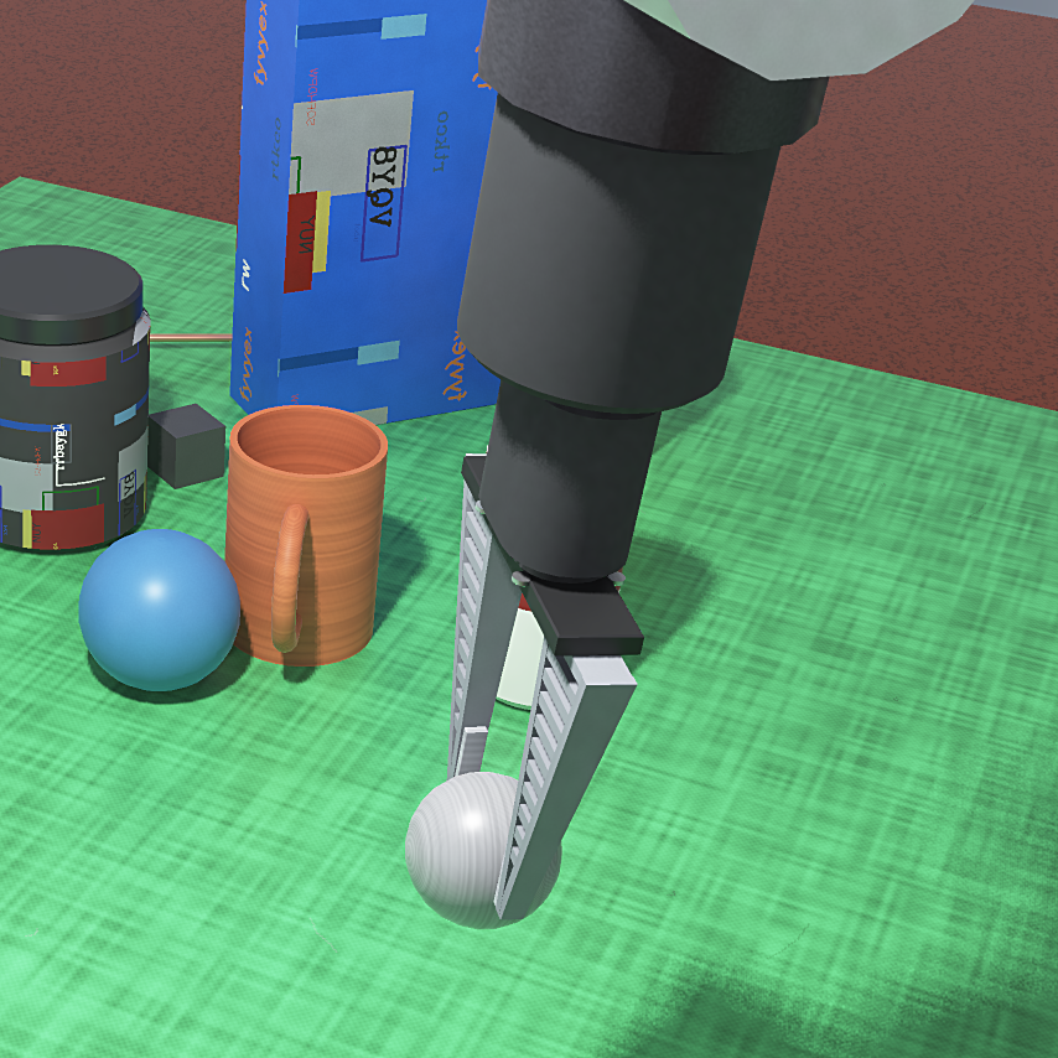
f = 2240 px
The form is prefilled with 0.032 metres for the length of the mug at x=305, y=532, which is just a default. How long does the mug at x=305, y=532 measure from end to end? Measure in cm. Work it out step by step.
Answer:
Distance ≈ 95.4 cm
Opposite edges: (299, 666), (310, 406)
Size in the image = √((310 - 299)² + (666 - 406)²) = 260 px
Actual size = distance × size in the image / focal length = 95.4 × 260 / 2240 = 11.1 cm
